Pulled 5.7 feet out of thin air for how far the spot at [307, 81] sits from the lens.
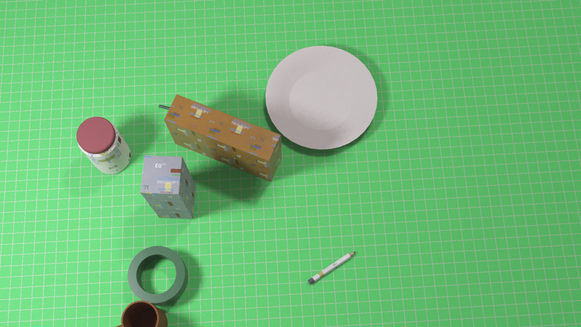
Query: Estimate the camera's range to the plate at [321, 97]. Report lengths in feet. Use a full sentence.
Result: The camera depth at the plate at [321, 97] is 5.1 feet.
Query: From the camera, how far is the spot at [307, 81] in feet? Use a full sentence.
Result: The distance from the camera to the spot at [307, 81] is 5.1 feet.
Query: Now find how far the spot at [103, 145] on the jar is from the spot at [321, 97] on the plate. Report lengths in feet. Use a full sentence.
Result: Between the spot at [321, 97] on the plate and the spot at [103, 145] on the jar, the distance is 1.5 feet.
